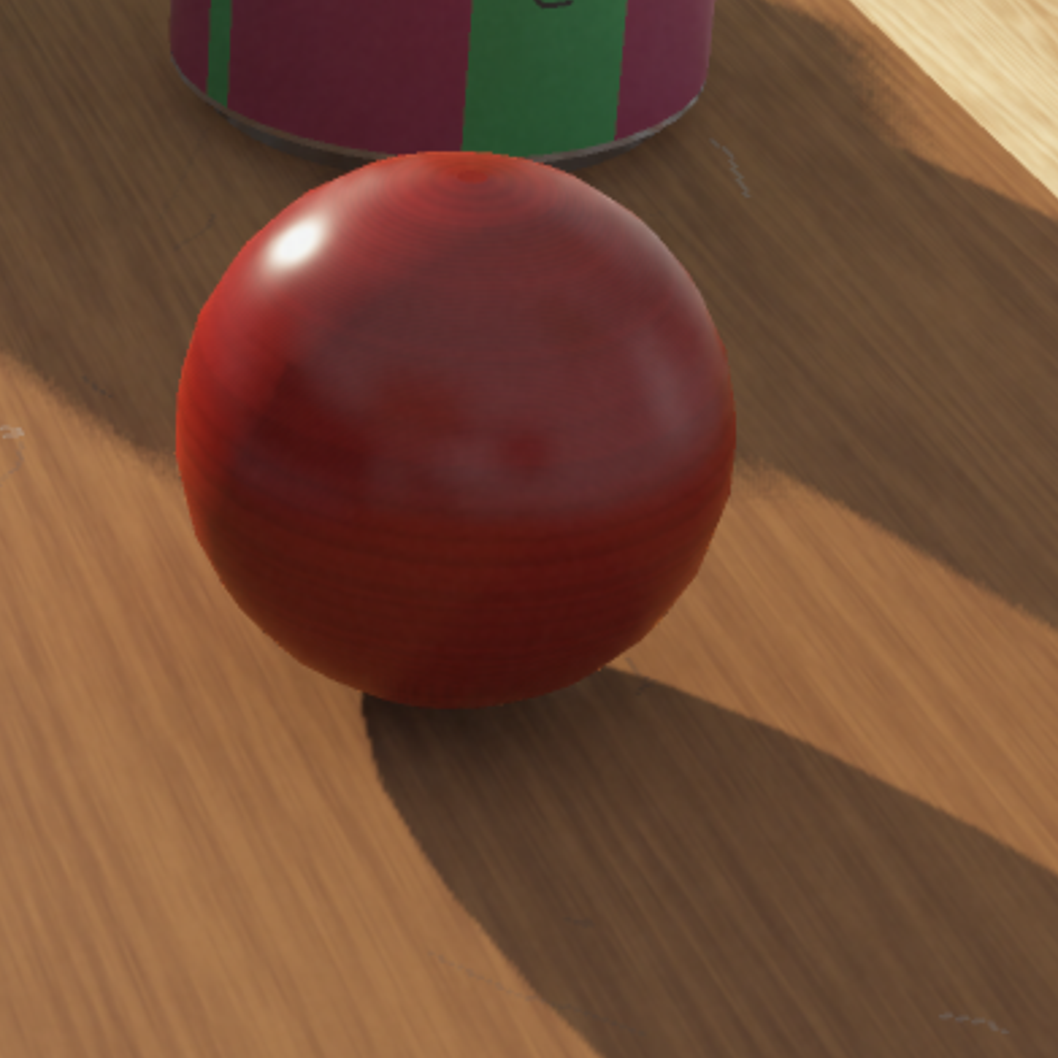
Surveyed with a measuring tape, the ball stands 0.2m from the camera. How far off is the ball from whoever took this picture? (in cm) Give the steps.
Depth ≈ 20.0 cm (given)
Answer: 20.0 cm
